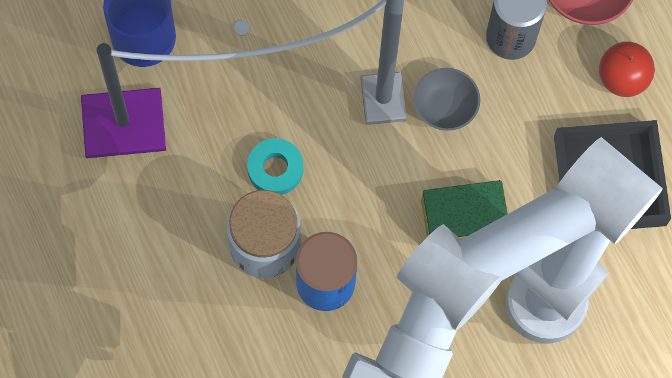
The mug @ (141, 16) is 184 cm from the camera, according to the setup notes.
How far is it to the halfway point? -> 92 cm
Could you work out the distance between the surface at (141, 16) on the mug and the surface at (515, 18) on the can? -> 36 cm
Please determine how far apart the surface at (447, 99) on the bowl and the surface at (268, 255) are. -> 25 cm
